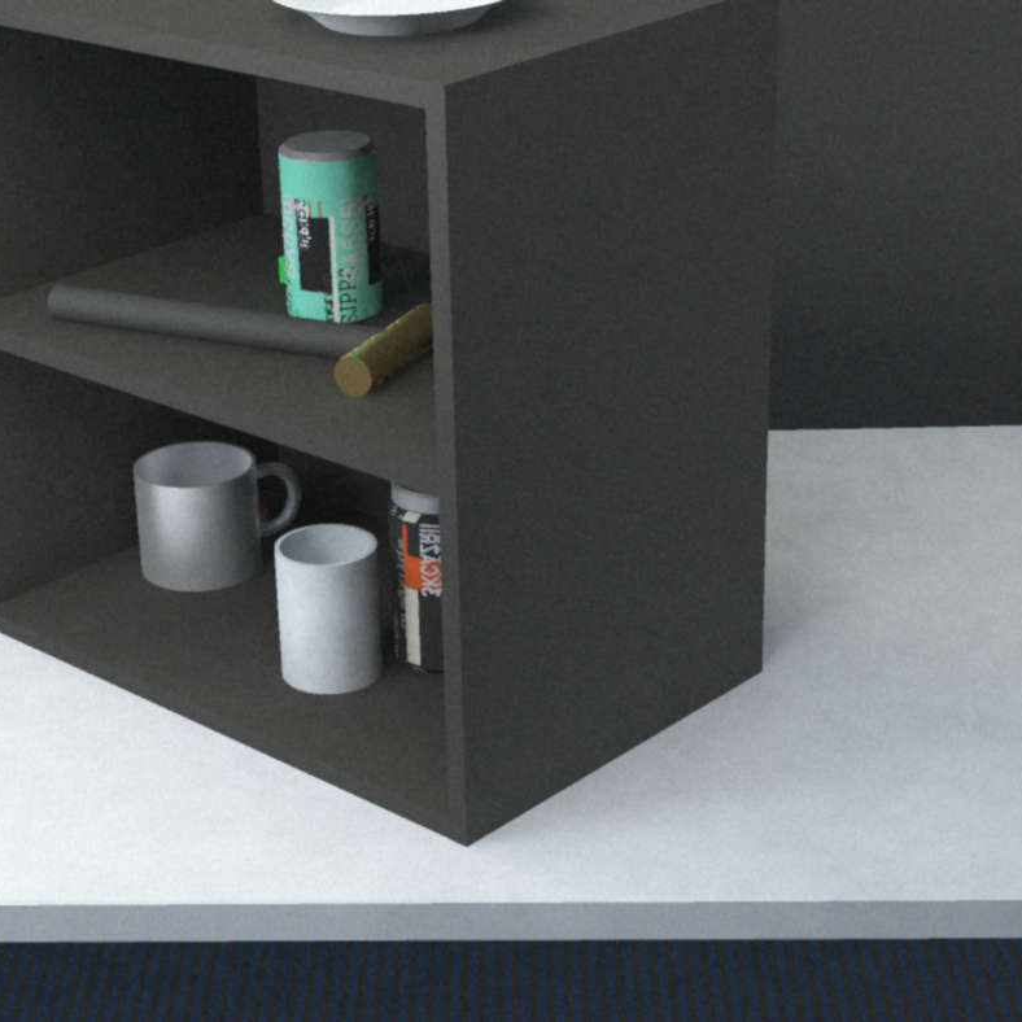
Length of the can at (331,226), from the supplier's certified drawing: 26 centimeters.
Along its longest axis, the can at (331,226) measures 26 centimeters.
